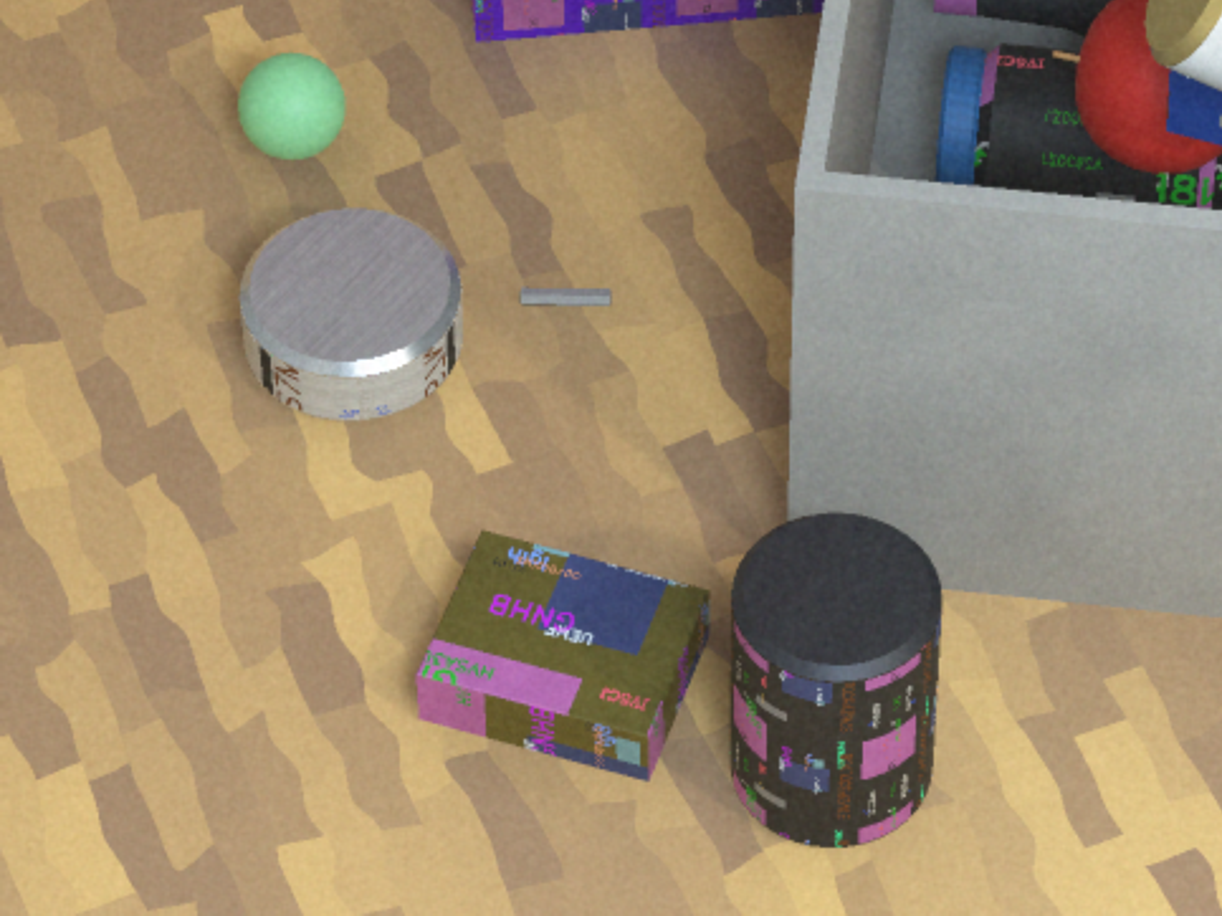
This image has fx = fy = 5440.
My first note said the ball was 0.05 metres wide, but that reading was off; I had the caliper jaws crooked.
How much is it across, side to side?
0.04 metres
